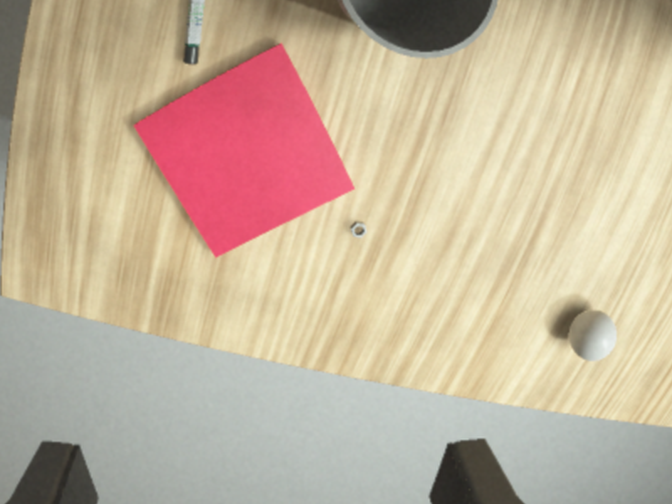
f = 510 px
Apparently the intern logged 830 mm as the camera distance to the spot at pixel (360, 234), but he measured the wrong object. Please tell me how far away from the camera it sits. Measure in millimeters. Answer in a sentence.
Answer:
It's about 339 mm away.
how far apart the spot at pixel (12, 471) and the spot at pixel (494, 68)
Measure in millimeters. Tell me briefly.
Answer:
Just about 1617 mm.
